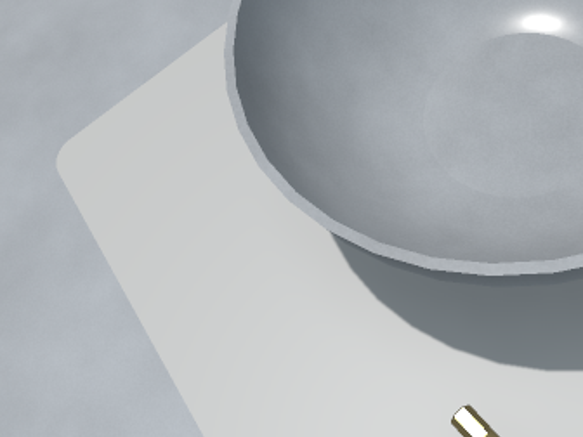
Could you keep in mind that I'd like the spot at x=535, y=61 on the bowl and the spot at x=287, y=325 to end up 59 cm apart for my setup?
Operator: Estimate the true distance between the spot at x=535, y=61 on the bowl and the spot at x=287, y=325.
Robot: 12.5 cm
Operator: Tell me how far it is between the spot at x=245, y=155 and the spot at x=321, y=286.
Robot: 6.3 cm
